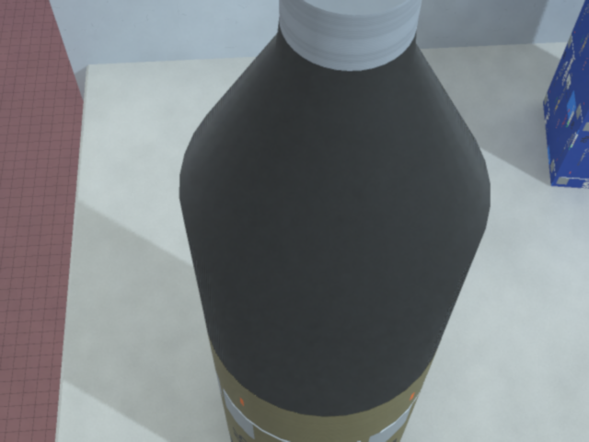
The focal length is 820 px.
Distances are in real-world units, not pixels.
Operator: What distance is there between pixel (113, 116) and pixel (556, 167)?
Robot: 283 mm
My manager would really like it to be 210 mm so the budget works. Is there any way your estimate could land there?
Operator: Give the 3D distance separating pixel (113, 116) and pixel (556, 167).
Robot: 283 mm
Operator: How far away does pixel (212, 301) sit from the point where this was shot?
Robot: 241 mm
